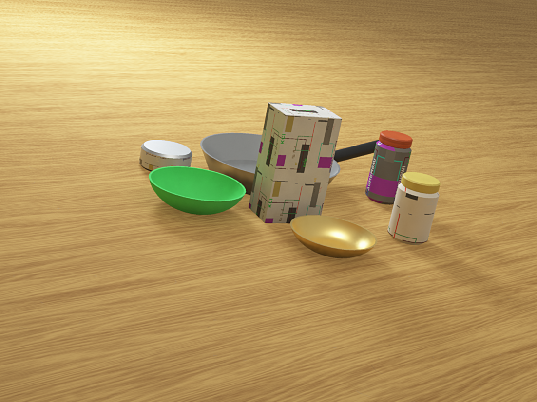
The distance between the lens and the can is 5.2 ft.
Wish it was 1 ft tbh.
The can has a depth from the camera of 5.2 ft.
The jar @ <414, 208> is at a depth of 4.8 ft.
